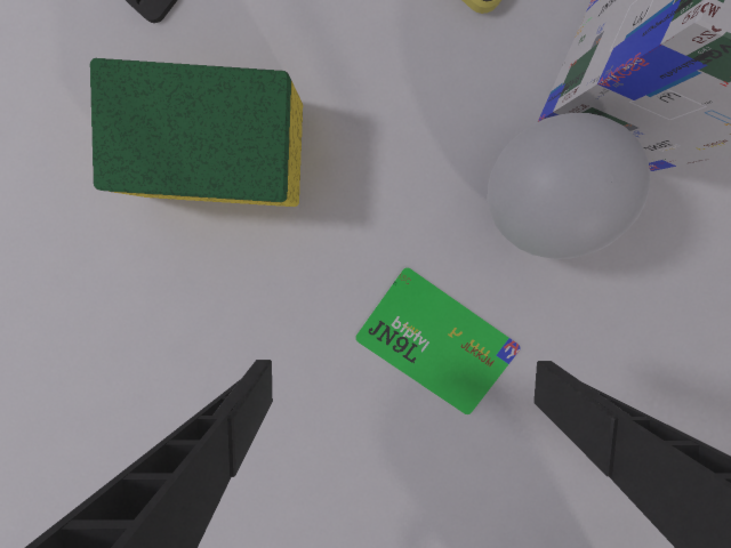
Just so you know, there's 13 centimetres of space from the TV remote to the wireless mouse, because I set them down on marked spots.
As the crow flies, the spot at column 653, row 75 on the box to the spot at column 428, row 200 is 10.5 centimetres.
